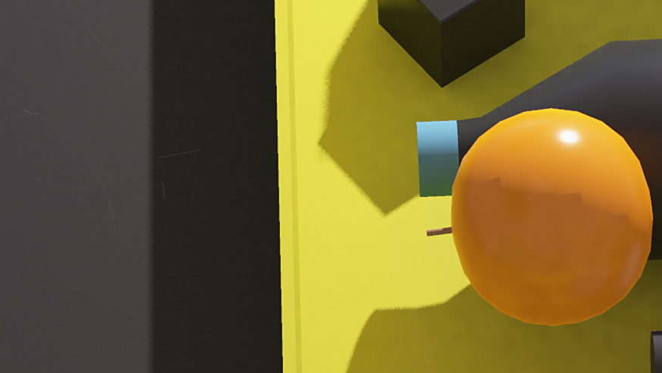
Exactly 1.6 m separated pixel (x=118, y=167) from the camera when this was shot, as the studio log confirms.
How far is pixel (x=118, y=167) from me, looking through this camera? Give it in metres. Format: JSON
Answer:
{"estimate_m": 1.6}
